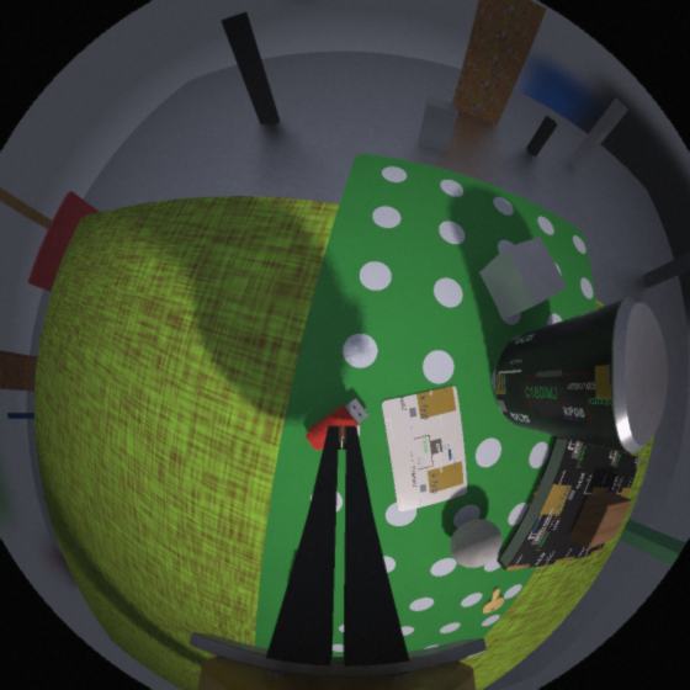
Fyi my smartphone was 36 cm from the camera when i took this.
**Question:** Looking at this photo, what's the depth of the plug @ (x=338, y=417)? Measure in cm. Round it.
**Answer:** 15

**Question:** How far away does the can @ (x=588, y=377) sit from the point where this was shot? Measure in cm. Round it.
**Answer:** 7

